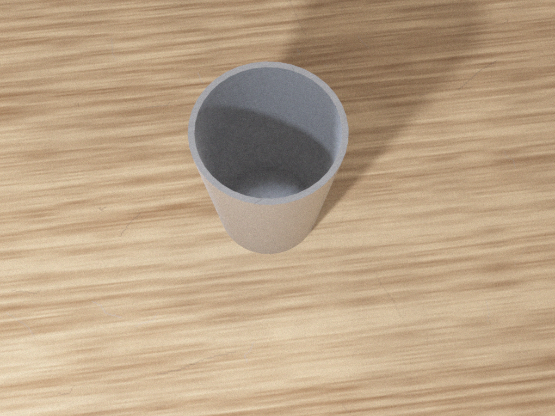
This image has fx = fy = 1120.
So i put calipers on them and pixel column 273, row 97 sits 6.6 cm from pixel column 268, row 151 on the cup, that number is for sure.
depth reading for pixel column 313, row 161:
78.9 cm.
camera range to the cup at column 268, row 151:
81.2 cm.
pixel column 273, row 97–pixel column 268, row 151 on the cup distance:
6.6 cm.
